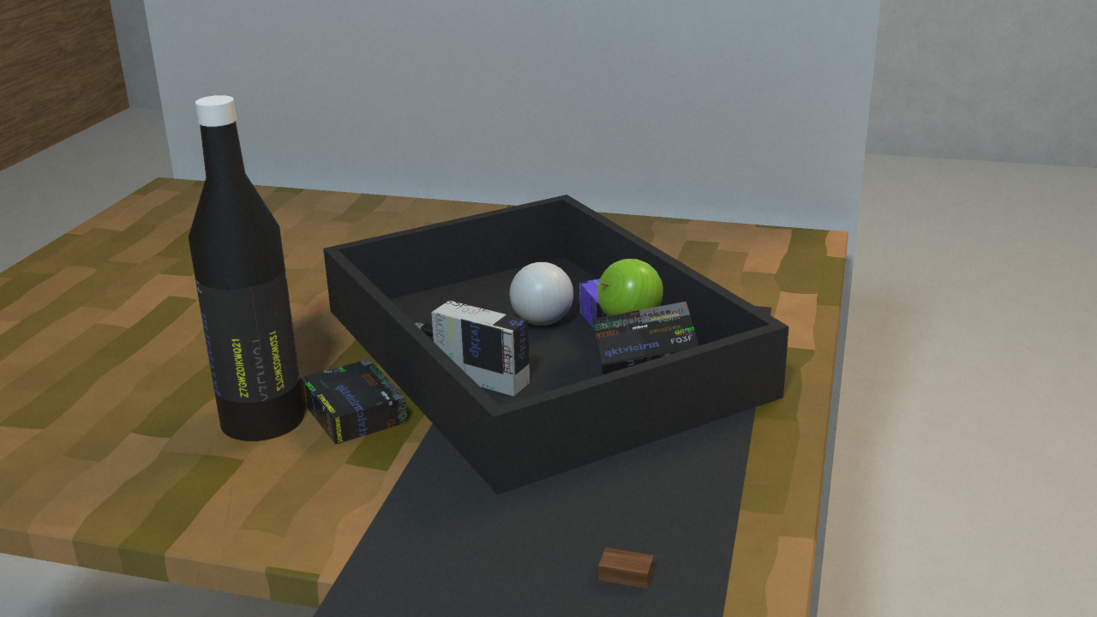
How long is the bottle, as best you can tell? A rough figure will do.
31 cm.
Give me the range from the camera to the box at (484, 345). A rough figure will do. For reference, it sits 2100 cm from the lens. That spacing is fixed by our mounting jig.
2100 cm can't be right. It looks like about 109 cm.
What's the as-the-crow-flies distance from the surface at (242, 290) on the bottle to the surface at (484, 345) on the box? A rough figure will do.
23 cm.
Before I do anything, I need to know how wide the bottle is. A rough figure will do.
7 cm.
